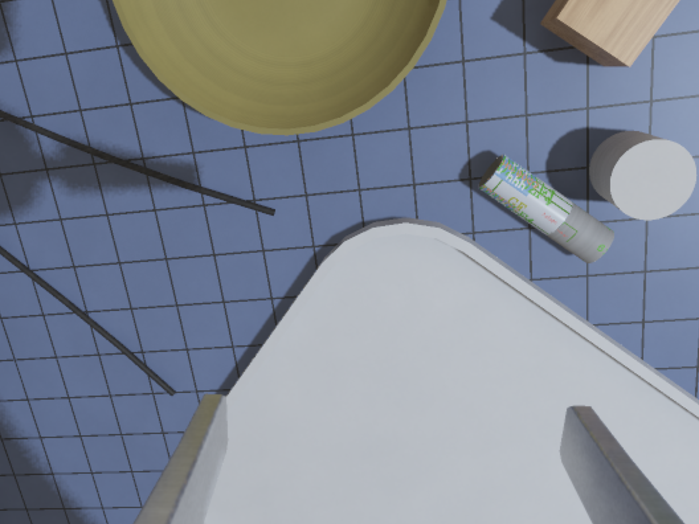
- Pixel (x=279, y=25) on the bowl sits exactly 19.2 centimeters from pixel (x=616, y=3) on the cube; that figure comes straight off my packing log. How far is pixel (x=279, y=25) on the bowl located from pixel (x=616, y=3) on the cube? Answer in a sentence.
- It's 19.2 centimeters, as stated.
